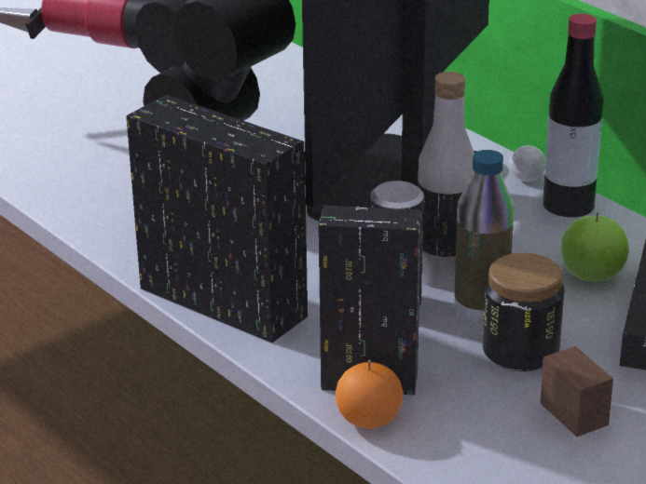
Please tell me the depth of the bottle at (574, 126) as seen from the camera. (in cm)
approx. 179 centimetres
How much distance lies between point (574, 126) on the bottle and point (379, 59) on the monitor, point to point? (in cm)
approx. 23 centimetres
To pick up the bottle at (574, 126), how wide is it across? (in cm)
approx. 6 centimetres
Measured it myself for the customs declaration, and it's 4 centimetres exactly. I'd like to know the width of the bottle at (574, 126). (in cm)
4 centimetres
